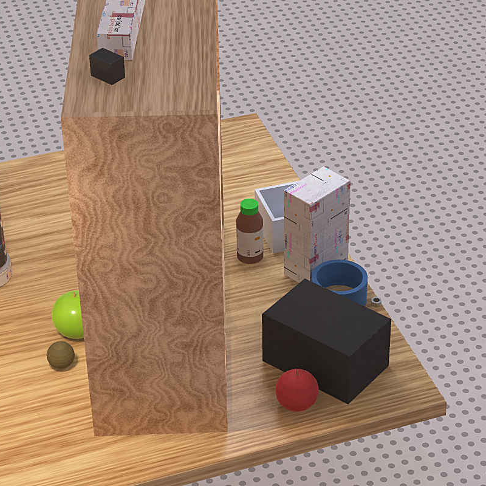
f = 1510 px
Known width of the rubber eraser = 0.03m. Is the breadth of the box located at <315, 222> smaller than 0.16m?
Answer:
Yes
